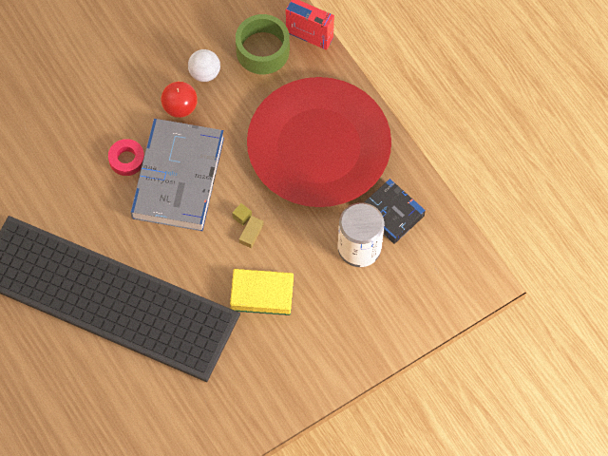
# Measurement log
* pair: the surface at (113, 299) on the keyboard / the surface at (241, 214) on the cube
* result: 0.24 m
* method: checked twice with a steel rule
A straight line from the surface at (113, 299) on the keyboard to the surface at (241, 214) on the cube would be 0.24 m long.
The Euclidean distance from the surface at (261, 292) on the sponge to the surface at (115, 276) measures 0.23 m.
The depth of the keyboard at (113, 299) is 2.72 m.
